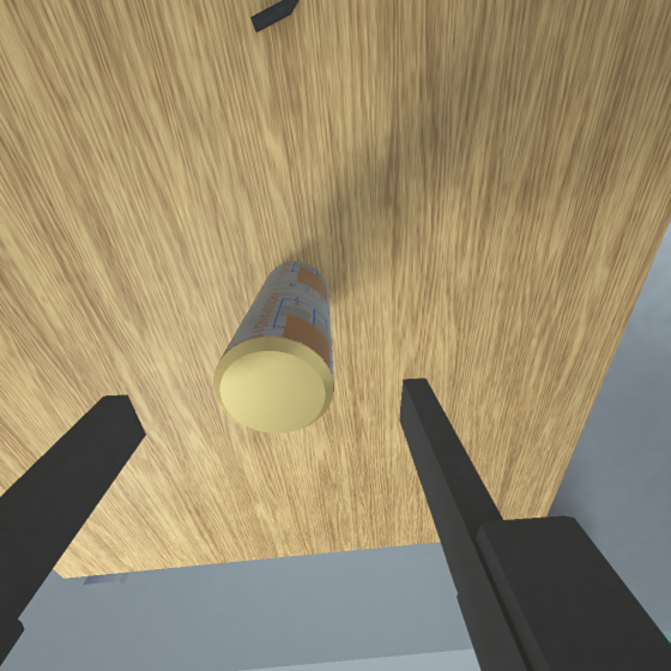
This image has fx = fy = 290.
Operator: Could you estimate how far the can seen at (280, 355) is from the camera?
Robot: 117mm
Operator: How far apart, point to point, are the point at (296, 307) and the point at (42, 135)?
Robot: 209mm
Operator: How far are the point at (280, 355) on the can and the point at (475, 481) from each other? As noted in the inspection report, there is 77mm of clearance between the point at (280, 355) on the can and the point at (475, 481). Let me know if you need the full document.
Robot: 77mm
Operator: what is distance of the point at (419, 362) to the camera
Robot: 282mm
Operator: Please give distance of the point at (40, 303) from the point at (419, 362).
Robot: 332mm
